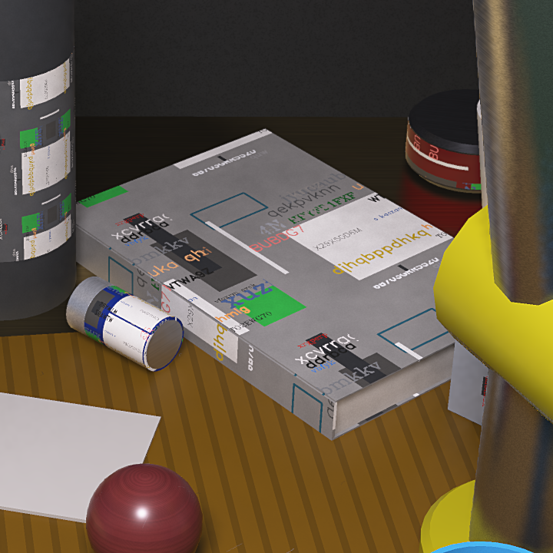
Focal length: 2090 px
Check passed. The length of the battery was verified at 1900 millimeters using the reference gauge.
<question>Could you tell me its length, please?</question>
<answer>Roughly 69 millimeters. The 1900 millimeters figure must have the wrong number or unit.</answer>
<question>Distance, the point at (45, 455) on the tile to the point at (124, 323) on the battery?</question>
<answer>99 millimeters</answer>
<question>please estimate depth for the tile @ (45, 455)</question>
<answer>1103 millimeters</answer>
